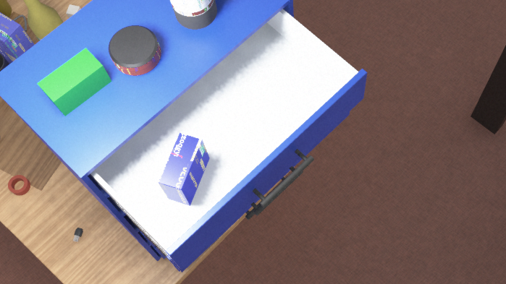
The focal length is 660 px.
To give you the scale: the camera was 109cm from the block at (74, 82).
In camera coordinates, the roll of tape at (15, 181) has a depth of 168.2cm.
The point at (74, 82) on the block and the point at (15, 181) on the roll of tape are 71.2cm apart.
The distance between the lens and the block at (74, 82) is 109cm.
